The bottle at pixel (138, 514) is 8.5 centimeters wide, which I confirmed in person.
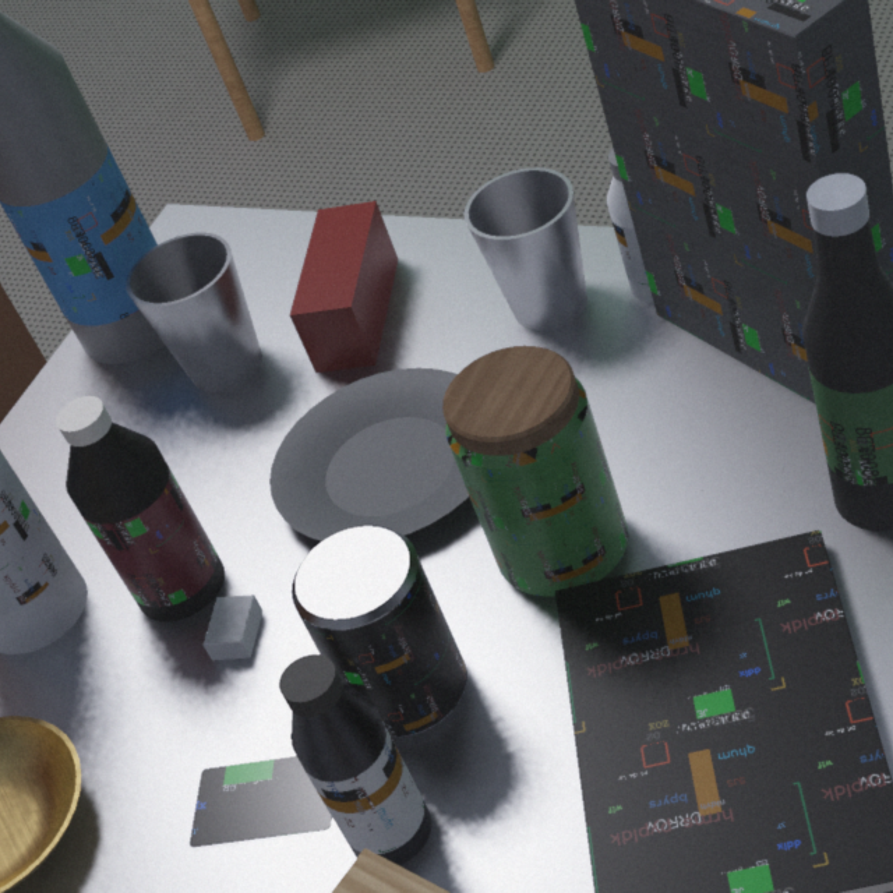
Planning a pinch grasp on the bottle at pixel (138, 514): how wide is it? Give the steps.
Real size ~ 8.5 cm (from the question)
No estimate is needed, so the answer is 8.5 cm.
